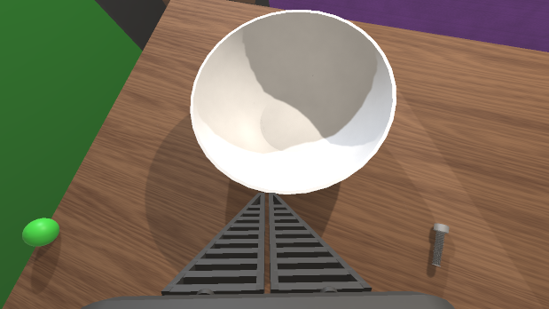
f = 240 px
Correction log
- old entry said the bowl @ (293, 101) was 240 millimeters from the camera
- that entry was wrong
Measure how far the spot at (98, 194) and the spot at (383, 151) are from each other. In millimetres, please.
My estimate is 360 millimeters.

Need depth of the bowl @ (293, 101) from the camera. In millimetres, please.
It's 308 millimeters away.

